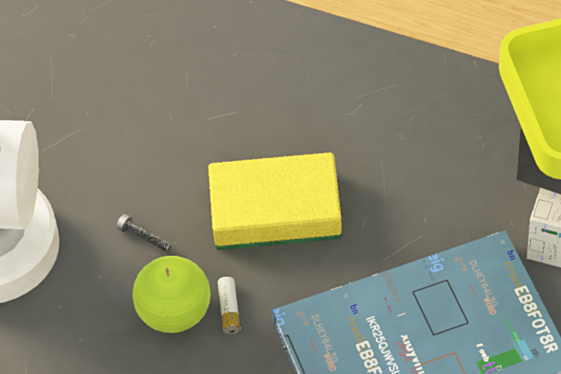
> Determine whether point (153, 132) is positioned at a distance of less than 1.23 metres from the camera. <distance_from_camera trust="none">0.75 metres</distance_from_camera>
nope
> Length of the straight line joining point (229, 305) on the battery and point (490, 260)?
0.23 metres
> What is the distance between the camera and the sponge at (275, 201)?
1.85 metres
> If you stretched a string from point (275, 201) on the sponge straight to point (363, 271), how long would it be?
0.1 metres
